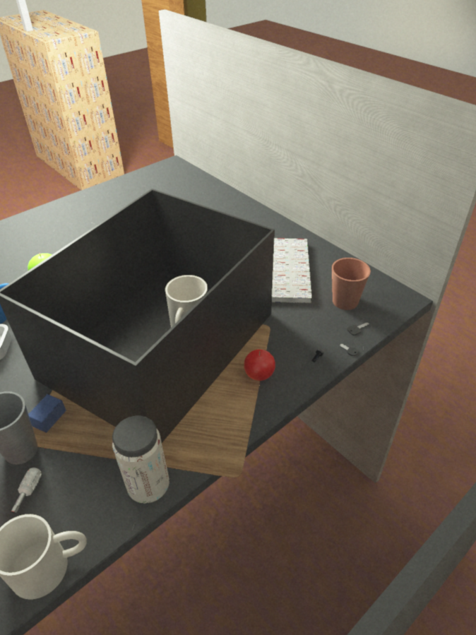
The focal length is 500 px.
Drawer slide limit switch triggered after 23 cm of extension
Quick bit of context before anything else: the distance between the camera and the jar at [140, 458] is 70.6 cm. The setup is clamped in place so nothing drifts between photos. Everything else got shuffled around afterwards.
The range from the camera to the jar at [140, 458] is 70.6 cm.
